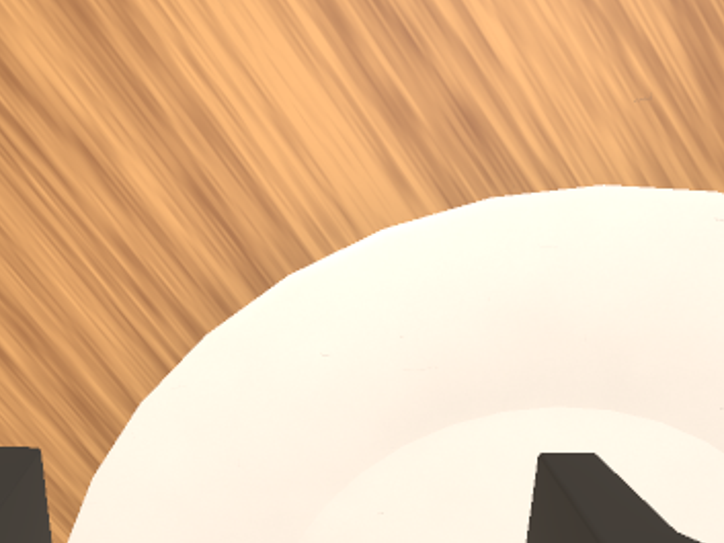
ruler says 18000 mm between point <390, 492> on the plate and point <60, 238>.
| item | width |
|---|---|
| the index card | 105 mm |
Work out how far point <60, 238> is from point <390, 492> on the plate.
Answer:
Roughly 104 mm. The 18000 mm figure must have the wrong number or unit.
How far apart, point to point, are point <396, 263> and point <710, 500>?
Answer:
106 mm
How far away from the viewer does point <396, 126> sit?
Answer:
161 mm
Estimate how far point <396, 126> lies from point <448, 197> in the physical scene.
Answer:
20 mm
